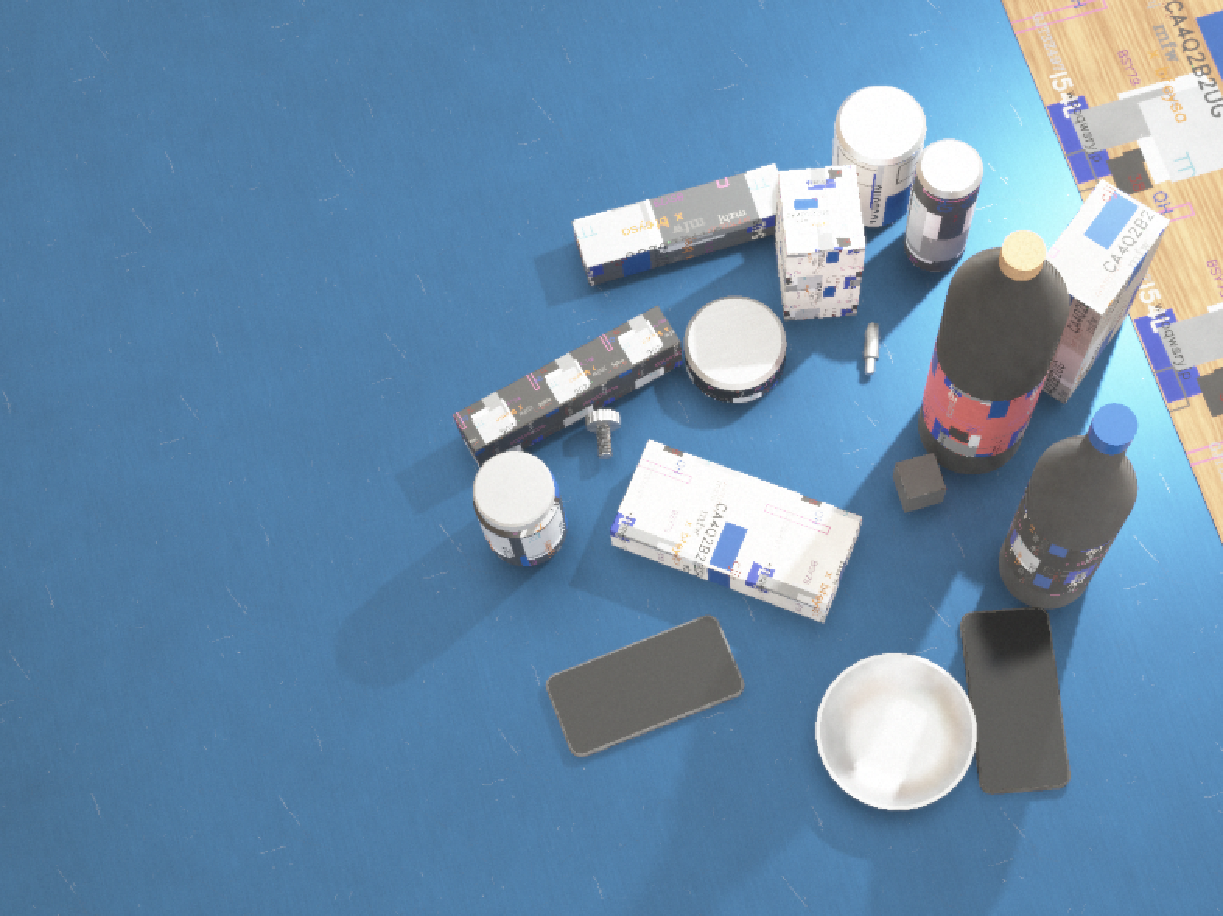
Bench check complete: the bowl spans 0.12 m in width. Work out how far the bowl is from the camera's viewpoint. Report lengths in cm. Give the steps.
Actual span = 12.0 cm (from the question)
Endpoints: (839, 675), (952, 787)
Span in pixels = √((952 - 839)² + (787 - 675)²) = 159 px
Focal length ≈ 1870 px
Depth = focal length · actual span / span in pixels = 1870 · 12.0 / 159 = 141.1 cm
